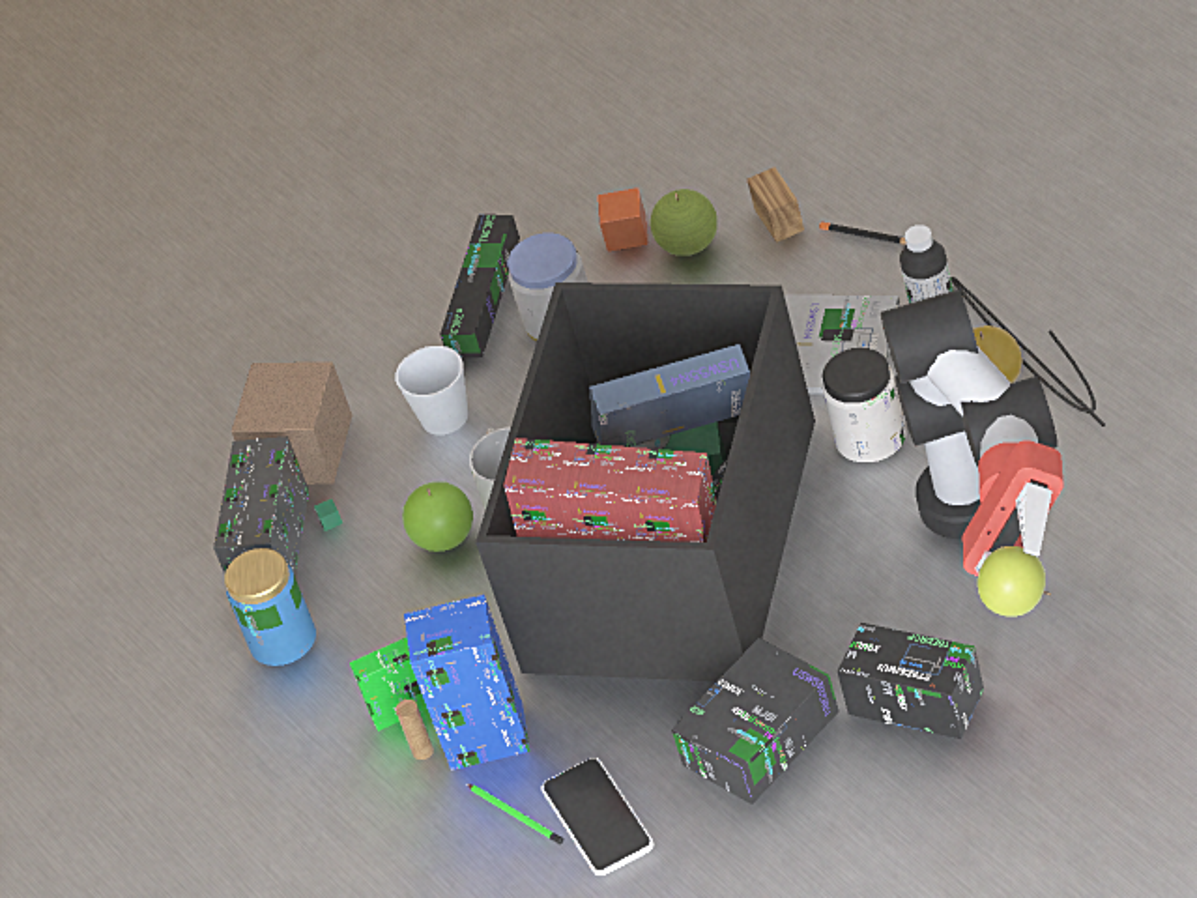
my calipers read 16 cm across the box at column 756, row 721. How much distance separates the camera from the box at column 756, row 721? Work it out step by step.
Actual size = 16.0 cm (as stated)
Endpoints: (703, 775), (807, 664)
Size in the image = √((807 - 703)² + (775 - 664)²) = 152 px
Focal length ≈ 4100 px
Distance from the camera = focal length × actual size / size in the image = 4100 × 16.0 / 152 = 431.6 cm
